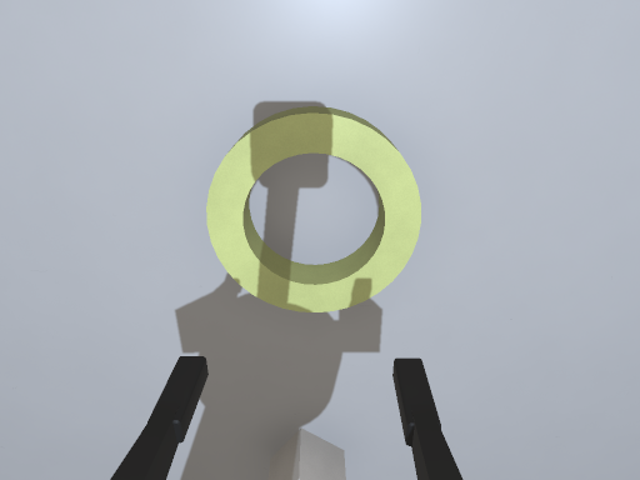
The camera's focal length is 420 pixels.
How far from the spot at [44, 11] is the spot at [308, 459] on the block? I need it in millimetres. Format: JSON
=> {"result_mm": 312}
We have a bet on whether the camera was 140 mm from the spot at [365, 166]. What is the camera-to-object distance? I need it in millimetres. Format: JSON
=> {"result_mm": 213}
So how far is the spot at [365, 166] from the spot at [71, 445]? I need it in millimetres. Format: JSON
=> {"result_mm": 316}
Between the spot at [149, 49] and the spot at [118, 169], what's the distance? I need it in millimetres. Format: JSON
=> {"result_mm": 67}
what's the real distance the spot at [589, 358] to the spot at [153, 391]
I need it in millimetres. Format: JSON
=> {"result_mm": 312}
